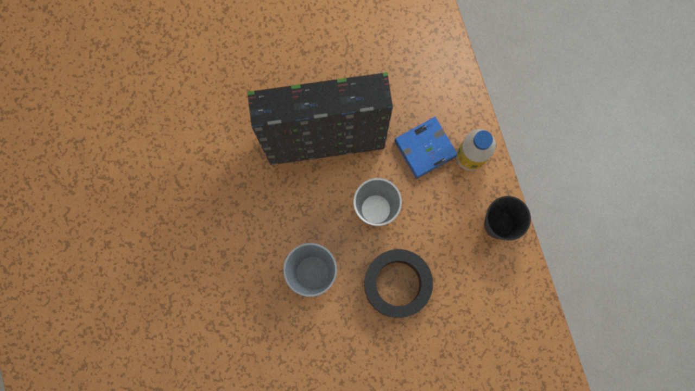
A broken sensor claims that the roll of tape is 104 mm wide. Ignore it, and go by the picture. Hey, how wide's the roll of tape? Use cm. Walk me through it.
Depth ~ 136.1 cm
Opposite edges: (364, 283), (433, 283)
Apparent size = 433 - 364 = 69 px
Focal length ~ 810 px
Real size = depth * apparent size / focal length = 136.1 * 69 / 810 = 11.6 cm
